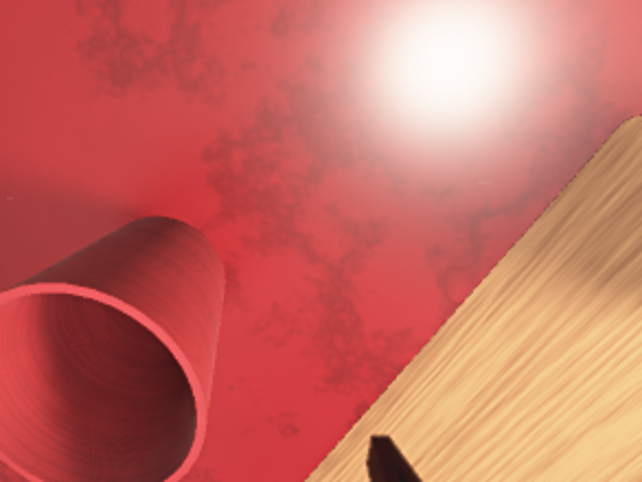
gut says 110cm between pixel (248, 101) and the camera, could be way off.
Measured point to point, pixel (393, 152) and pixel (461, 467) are 17.2cm apart.
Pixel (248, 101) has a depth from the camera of 25.5cm.
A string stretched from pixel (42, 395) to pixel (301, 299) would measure 12.6cm.
